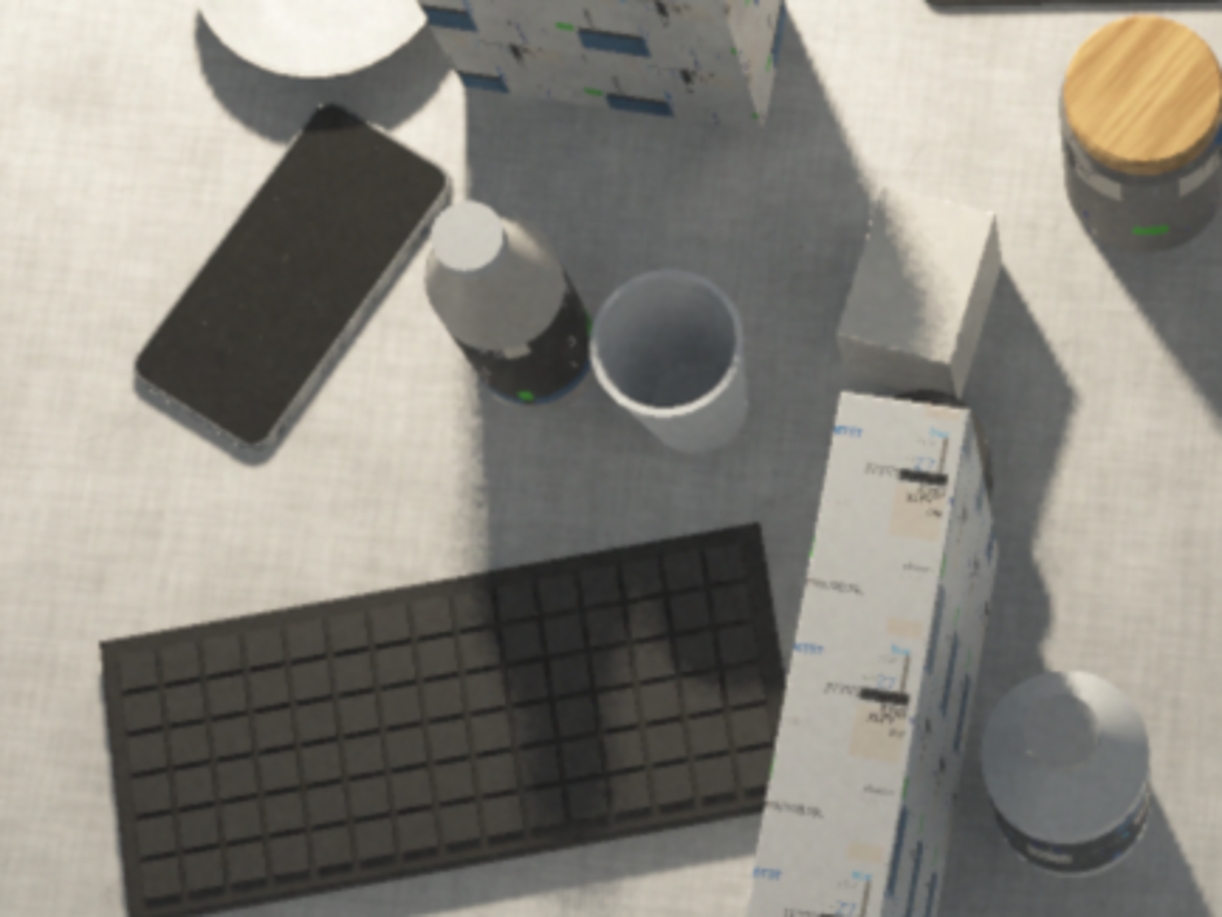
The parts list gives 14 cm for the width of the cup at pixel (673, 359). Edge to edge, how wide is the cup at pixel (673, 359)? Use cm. 14
